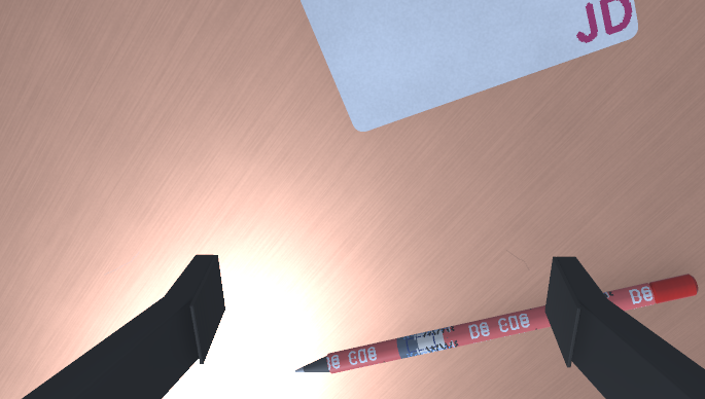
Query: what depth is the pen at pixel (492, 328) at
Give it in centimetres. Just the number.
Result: 20.8
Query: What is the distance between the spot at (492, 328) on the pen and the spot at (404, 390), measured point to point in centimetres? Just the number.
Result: 4.9
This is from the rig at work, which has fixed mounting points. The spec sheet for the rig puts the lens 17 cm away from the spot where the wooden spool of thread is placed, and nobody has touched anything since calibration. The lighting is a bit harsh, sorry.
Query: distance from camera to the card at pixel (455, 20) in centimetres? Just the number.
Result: 16.4
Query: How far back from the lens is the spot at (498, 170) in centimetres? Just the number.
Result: 18.6
